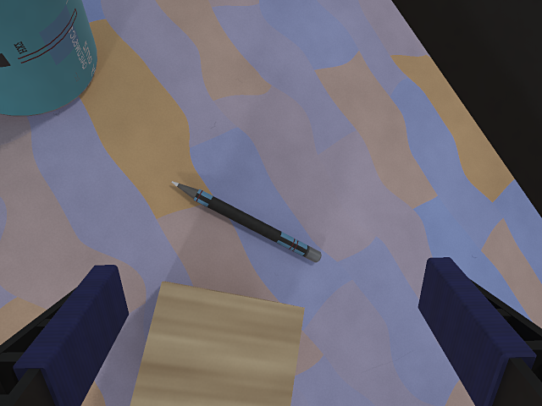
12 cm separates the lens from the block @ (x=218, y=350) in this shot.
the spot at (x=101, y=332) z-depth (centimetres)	9.4
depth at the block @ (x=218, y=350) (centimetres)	12
